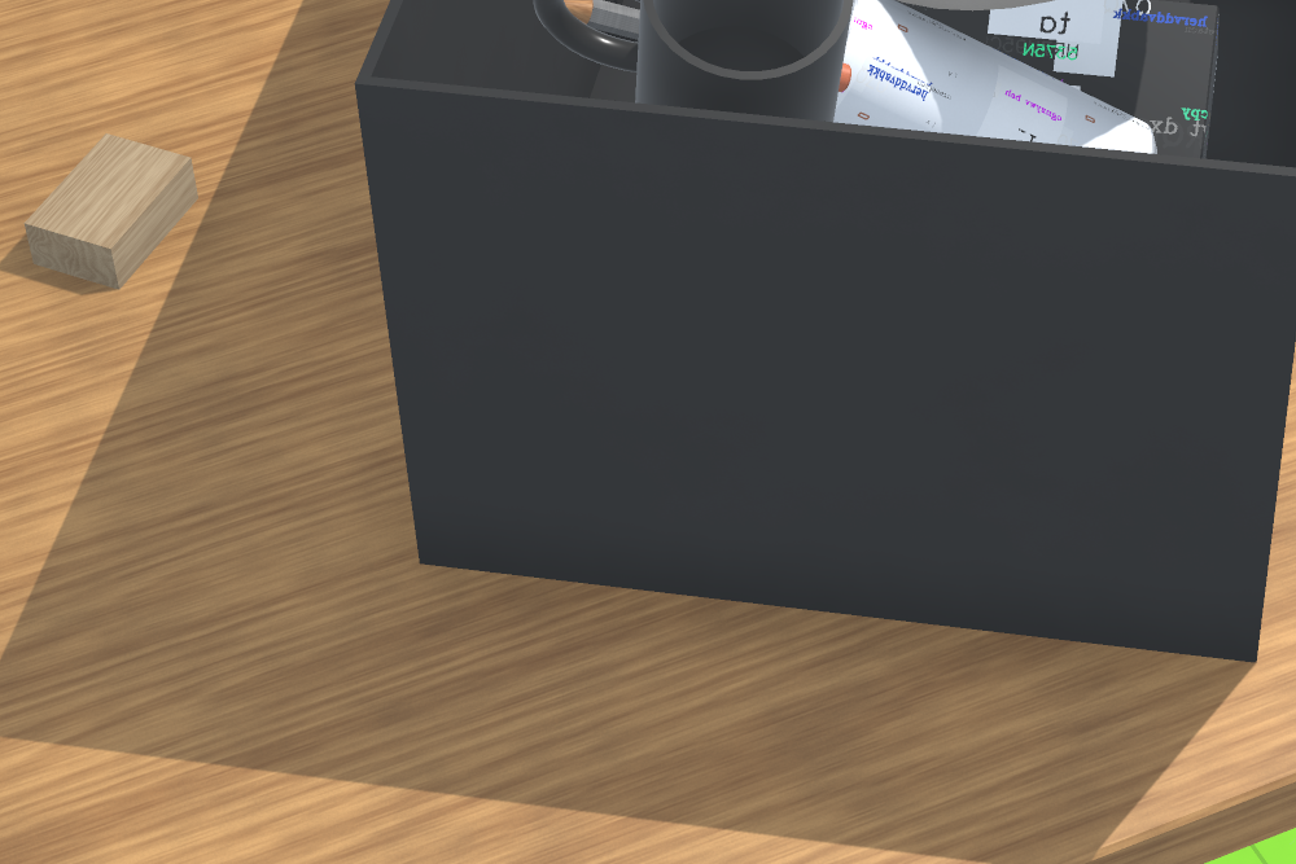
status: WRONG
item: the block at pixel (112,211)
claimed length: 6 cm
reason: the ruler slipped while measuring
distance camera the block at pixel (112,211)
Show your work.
Actual size ≈ 6.5 cm
Endpoints: (58, 271), (164, 150)
Apparent size = √((164 − 58)² + (271 − 150)²) = 161 px
Focal length ≈ 3340 px
Depth = focal length × actual size / apparent size = 3340 × 6.5 / 161 = 134.8 cm
